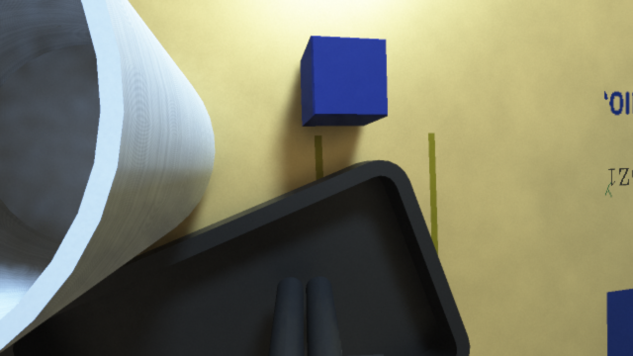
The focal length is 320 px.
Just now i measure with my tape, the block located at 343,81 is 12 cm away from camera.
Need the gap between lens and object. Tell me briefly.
12 cm from the camera.

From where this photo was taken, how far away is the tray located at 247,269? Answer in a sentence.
The camera is 14.2 cm from the tray located at 247,269.

